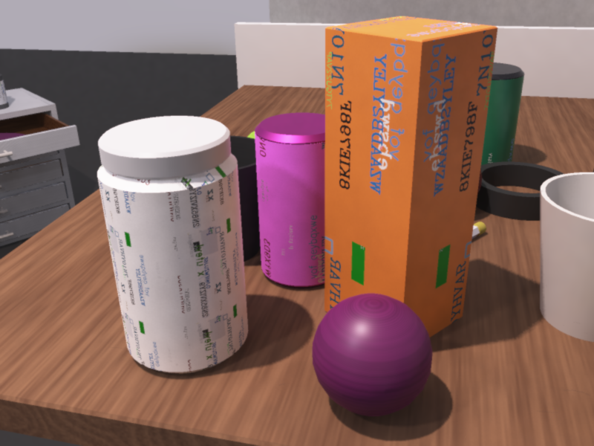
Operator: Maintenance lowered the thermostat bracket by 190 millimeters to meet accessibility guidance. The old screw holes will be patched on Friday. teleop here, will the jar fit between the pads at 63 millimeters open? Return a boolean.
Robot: false
